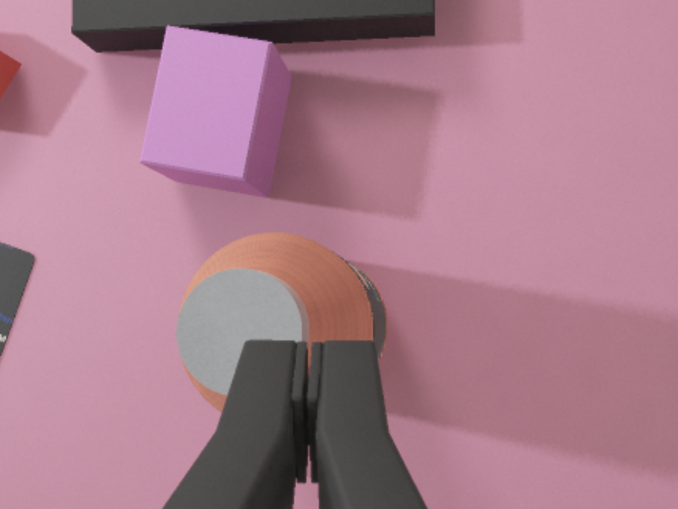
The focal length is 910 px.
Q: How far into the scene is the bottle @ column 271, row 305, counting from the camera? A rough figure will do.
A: 21 centimetres.
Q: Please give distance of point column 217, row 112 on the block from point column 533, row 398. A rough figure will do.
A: 16 centimetres.
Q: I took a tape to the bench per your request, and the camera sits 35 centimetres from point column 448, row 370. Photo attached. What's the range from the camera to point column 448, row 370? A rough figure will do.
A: 35 centimetres.
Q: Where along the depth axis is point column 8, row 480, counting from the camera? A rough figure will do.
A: 36 centimetres.
